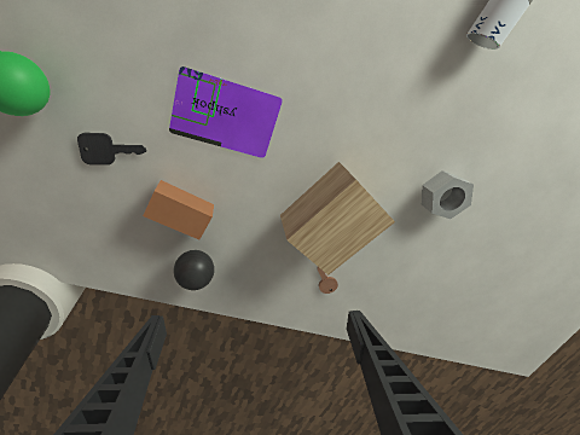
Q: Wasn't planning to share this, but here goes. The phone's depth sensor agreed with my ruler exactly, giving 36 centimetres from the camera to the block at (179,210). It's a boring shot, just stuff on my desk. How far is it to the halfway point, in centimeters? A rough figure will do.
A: 18 centimetres
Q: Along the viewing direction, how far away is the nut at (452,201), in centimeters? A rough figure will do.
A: 44 centimetres
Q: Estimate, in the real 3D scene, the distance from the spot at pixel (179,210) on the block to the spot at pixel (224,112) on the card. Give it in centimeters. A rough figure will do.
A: 12 centimetres
